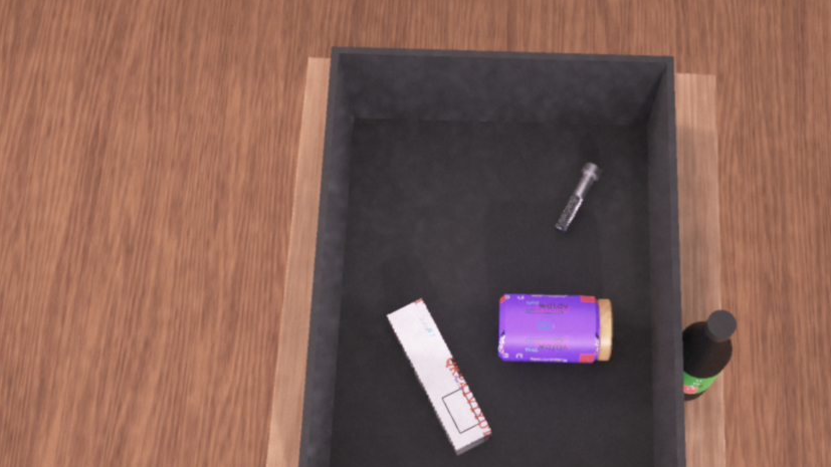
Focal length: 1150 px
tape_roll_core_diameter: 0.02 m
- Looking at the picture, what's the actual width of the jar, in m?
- 0.08 metres
